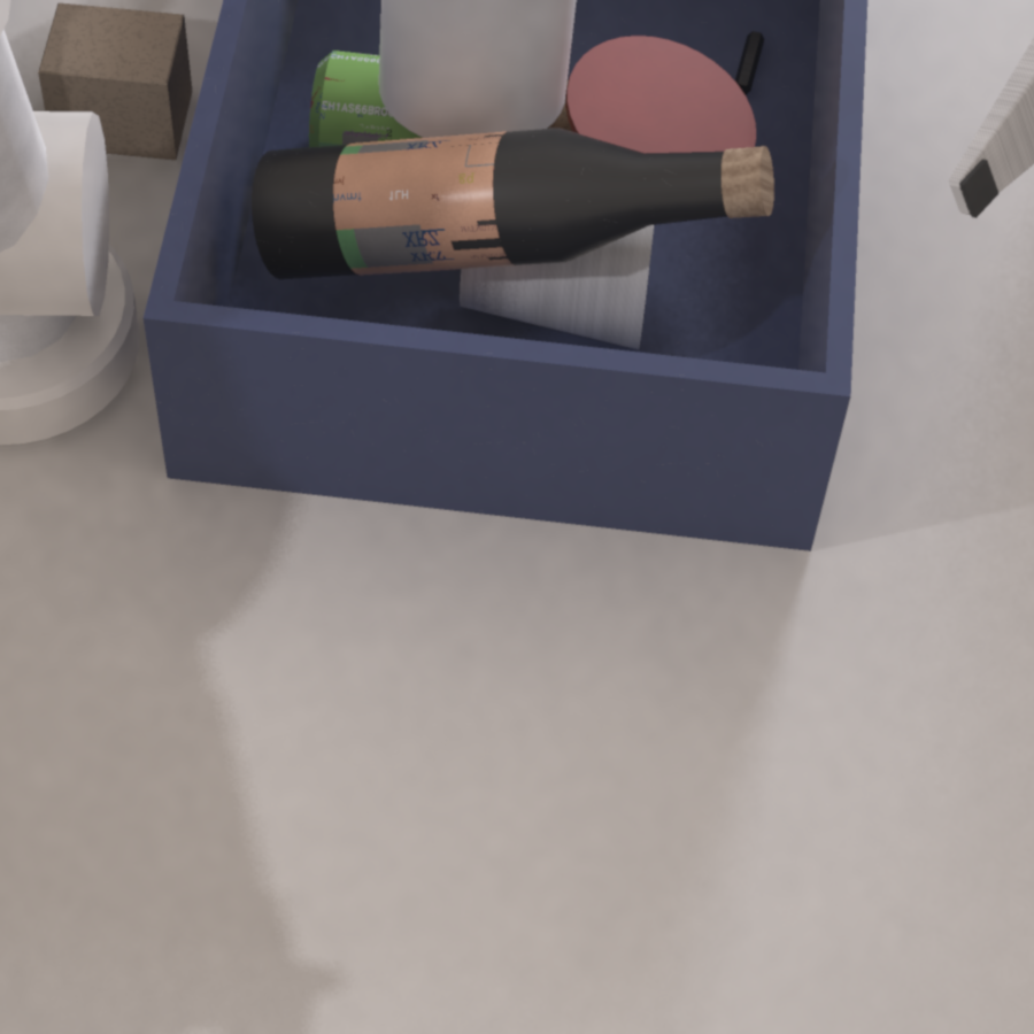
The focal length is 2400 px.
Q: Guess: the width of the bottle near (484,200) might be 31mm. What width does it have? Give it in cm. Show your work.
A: Distance ≈ 106.8 cm
Edge pixels: (508, 132), (517, 265)
Size in the image = √((517 − 508)² + (265 − 132)²) = 133 px
True size = distance × size in the image ÷ focal length = 106.8 × 133 ÷ 2400 = 5.9 cm
